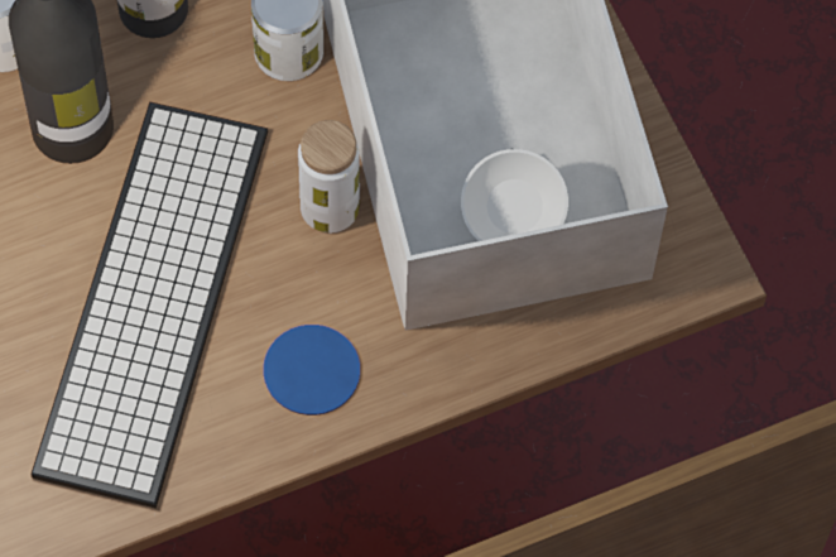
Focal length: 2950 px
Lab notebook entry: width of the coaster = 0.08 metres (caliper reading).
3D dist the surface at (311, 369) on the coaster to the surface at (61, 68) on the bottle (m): 0.33
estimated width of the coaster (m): 0.08
